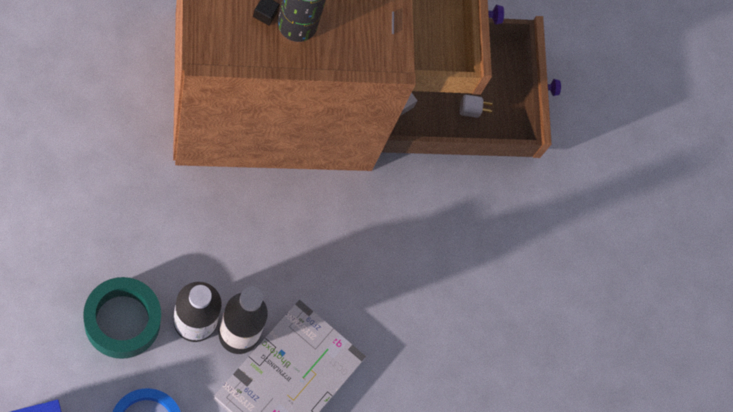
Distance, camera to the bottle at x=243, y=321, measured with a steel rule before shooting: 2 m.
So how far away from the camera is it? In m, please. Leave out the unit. 2
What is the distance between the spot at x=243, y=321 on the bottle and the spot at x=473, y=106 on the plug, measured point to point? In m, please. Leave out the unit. 0.55
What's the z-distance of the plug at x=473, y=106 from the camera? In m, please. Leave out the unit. 2.29
